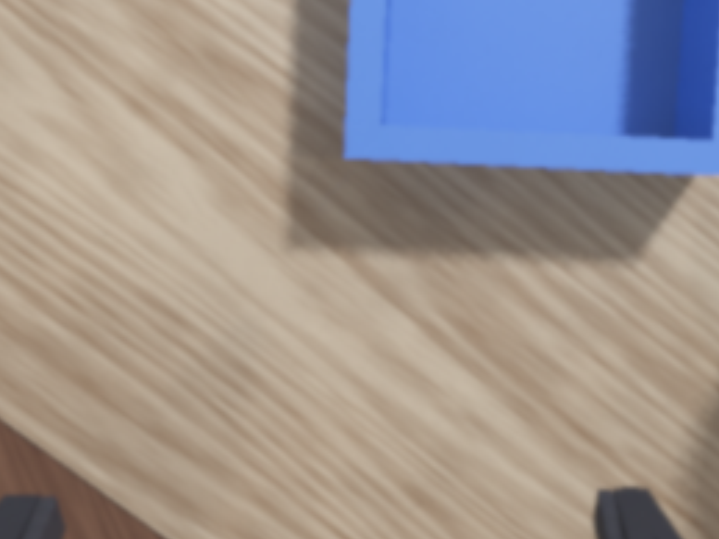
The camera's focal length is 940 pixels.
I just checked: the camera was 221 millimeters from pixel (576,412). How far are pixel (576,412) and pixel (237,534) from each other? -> 86 millimeters
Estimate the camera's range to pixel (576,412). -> 221 millimeters
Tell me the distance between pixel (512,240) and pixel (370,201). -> 34 millimeters
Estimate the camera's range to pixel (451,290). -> 219 millimeters
